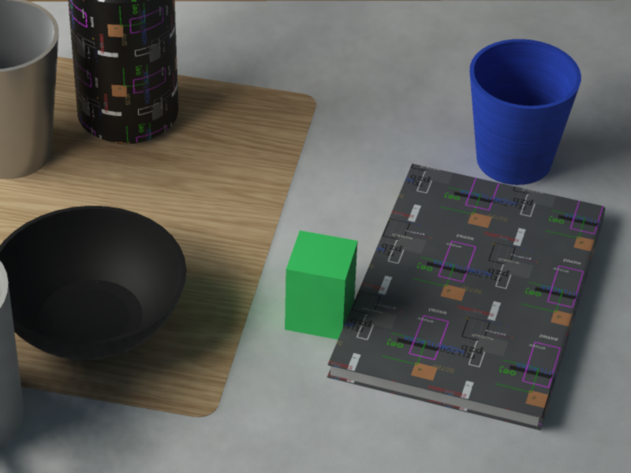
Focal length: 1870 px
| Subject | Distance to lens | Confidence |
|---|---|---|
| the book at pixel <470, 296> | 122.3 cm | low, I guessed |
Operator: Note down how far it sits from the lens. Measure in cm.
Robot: 122.1
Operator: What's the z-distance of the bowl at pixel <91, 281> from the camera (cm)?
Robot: 123.4
